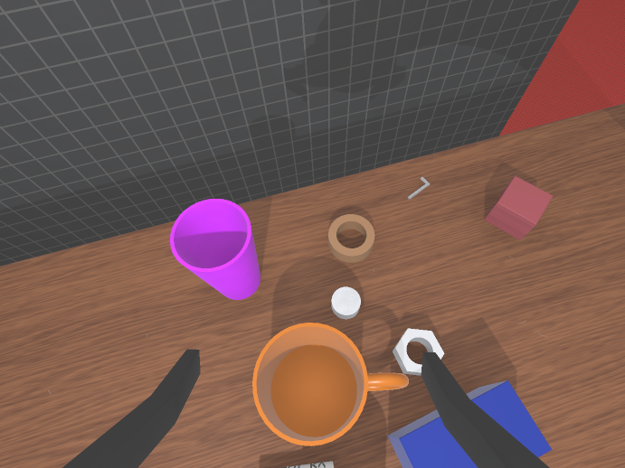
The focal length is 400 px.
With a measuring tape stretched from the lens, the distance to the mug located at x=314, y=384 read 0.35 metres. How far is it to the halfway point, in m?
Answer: Going by the figure you gave, it's 0.175 m.
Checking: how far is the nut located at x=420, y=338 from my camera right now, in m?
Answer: Depth: 0.352 m.
